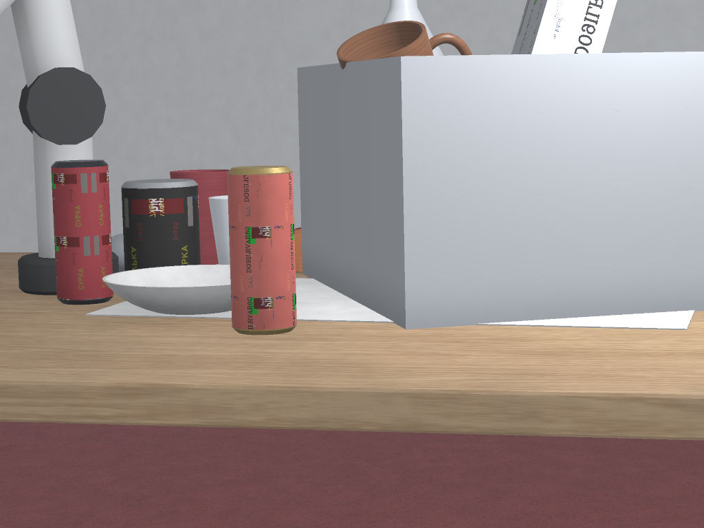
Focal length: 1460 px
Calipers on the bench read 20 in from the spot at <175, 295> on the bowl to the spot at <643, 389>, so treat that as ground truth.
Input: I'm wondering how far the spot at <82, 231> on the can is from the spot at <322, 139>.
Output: I get 11 in.
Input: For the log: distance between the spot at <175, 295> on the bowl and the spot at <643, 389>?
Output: Straight line: 20 in.
